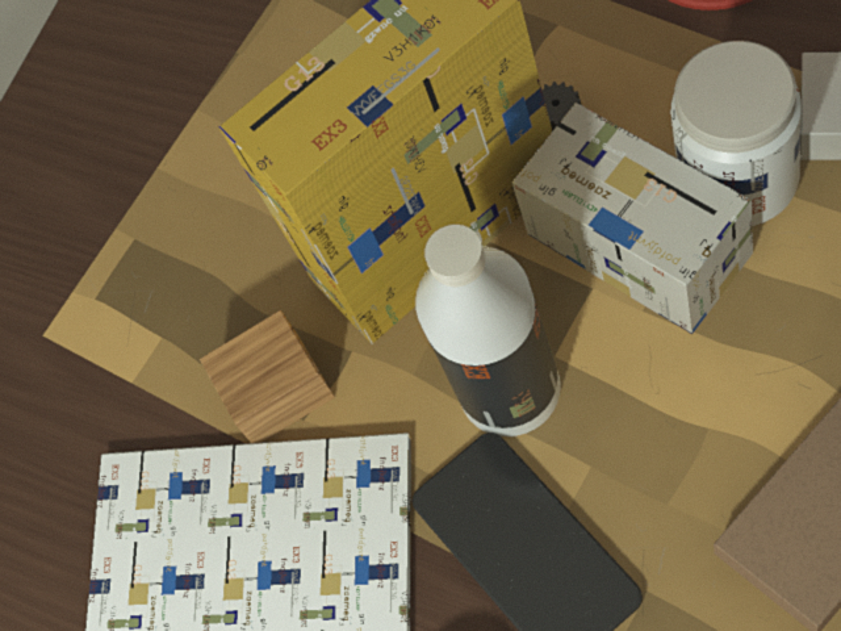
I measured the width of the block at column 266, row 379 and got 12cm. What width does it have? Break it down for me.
Physical size = 12.0 cm (your figure)
There's nothing to calculate: the width is 12.0 cm.
